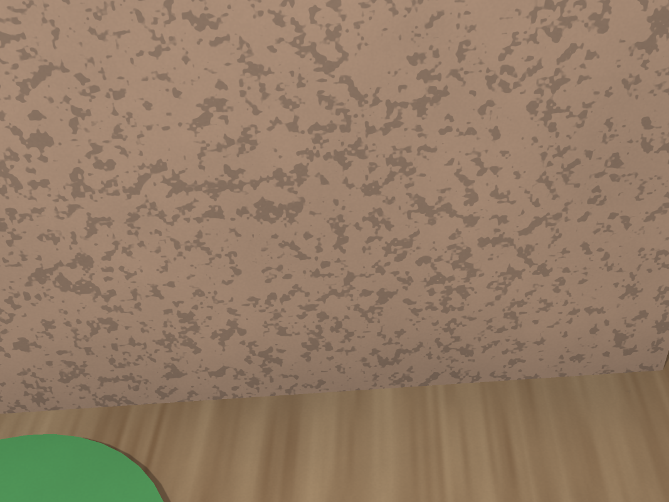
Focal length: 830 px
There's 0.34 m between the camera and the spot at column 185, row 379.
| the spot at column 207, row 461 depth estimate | 0.323 m. |
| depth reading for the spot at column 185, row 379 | 0.34 m. |
